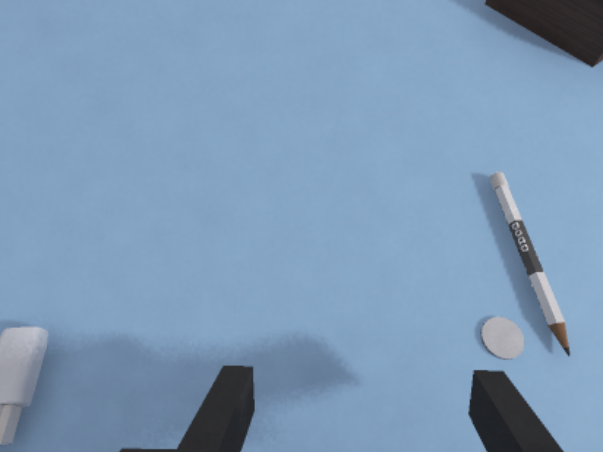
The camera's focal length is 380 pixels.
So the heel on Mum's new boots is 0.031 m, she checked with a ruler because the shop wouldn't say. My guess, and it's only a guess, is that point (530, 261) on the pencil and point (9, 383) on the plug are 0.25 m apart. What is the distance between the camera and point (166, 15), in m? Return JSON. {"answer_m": 0.357}
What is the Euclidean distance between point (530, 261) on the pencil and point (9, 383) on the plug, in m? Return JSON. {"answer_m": 0.266}
